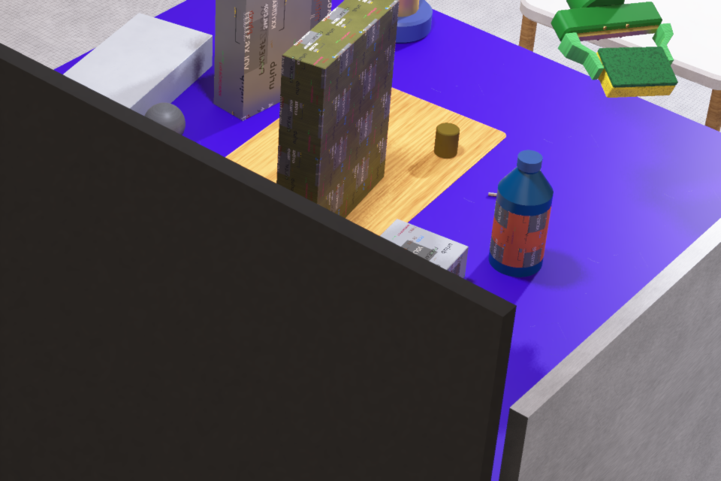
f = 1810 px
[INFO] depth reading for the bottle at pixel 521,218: 2.2 meters
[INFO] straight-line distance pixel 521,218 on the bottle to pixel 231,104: 0.51 meters
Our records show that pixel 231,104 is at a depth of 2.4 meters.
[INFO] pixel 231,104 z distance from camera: 2.4 meters
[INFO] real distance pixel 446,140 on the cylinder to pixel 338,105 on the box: 0.28 meters
